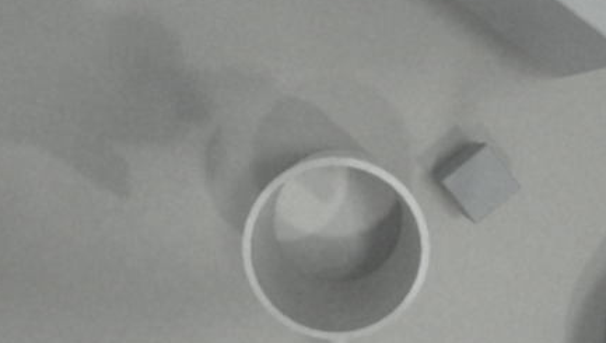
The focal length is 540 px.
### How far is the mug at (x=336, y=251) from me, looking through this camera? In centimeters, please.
roughly 29 cm

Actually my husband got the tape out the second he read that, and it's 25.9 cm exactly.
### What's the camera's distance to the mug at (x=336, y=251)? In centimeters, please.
25.9 cm

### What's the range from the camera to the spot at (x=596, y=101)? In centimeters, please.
roughly 24.8 cm

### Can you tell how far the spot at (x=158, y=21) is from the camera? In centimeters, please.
roughly 26.1 cm

